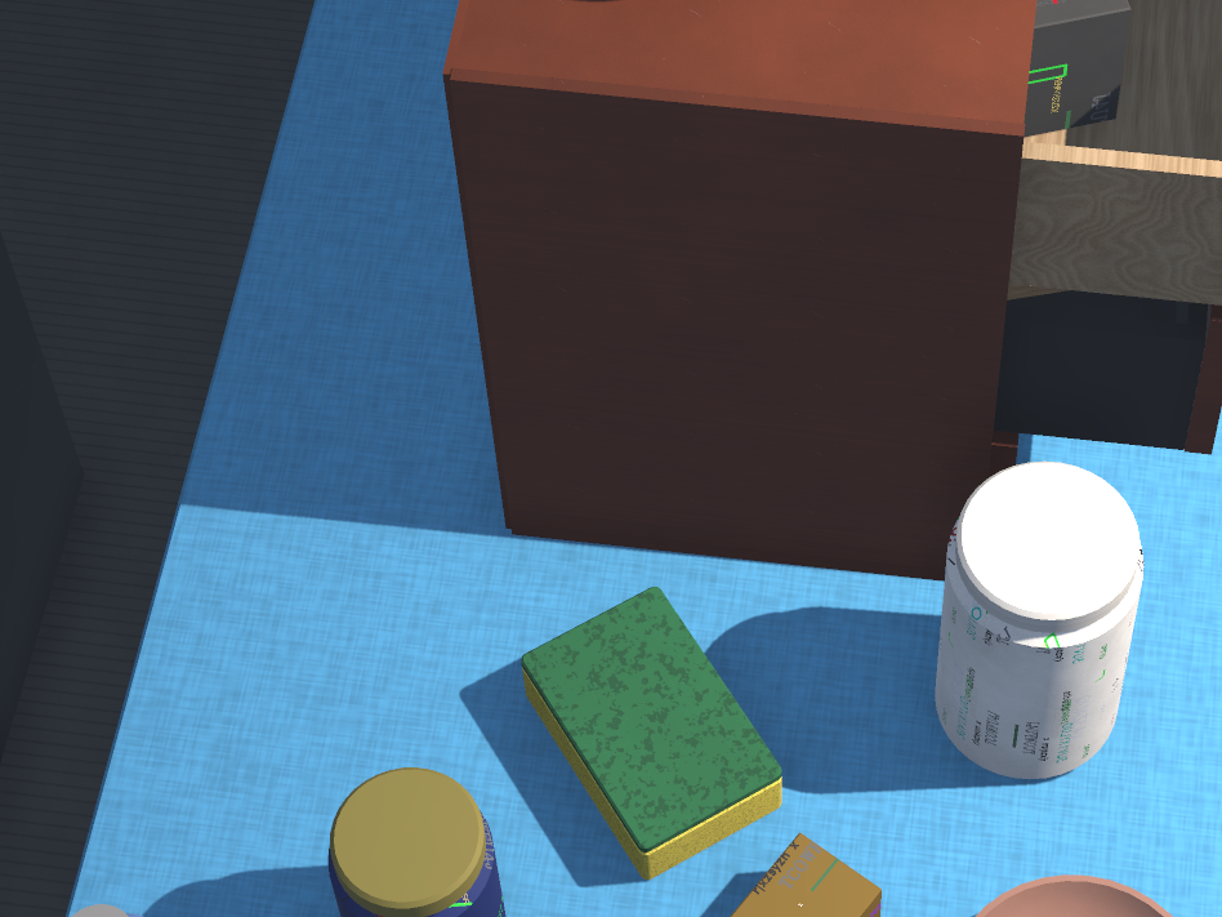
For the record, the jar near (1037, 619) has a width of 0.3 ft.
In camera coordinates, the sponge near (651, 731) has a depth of 5.4 ft.
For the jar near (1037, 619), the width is 0.3 ft.
